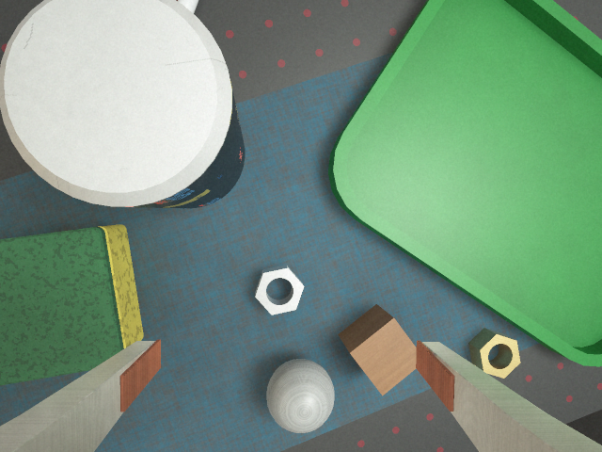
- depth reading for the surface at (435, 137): 0.243m.
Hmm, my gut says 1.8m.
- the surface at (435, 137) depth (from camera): 0.243m.
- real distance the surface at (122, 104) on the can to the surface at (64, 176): 0.026m.
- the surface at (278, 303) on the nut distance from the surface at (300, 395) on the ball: 0.053m.
